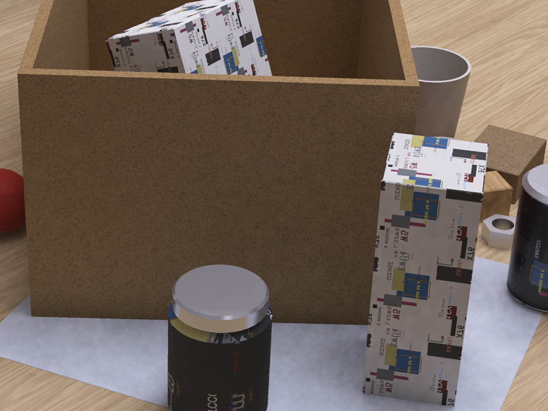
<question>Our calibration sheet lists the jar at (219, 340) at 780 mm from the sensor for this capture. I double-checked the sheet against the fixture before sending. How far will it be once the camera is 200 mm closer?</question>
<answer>580 mm</answer>
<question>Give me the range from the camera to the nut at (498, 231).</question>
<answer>1000 mm</answer>
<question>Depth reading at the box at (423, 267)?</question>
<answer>804 mm</answer>
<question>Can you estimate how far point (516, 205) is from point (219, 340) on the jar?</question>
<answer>359 mm</answer>
